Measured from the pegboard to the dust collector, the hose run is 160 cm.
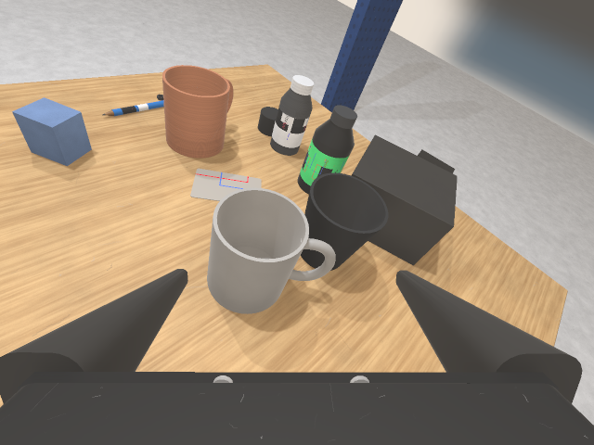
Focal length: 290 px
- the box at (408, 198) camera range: 33 cm
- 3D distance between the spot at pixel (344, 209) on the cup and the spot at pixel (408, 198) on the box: 7.3 cm
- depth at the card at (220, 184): 37.8 cm
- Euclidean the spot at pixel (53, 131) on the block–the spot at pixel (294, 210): 26.3 cm
